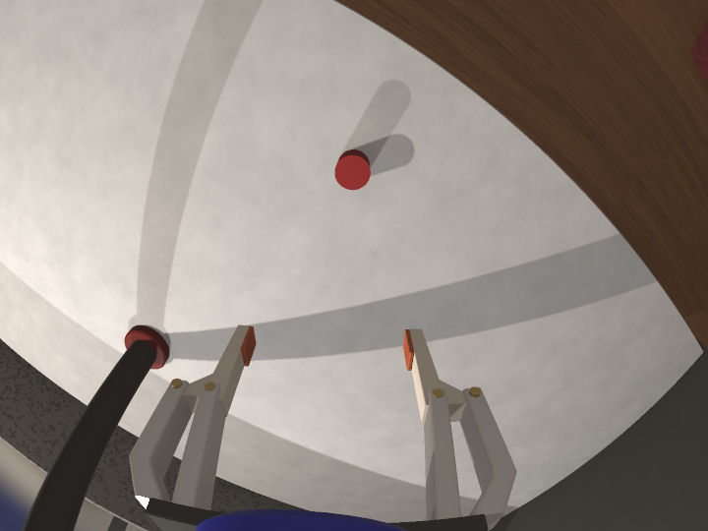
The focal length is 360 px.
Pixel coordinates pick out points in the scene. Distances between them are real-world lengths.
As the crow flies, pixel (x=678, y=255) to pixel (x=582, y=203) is 1.647 m.
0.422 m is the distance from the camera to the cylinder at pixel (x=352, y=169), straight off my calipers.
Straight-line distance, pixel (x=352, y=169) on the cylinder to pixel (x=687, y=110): 1.904 m.
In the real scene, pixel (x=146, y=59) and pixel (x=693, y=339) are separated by 1.27 m, point to point.
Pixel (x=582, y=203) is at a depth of 0.48 m.
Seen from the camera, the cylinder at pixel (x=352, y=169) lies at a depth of 0.422 m.
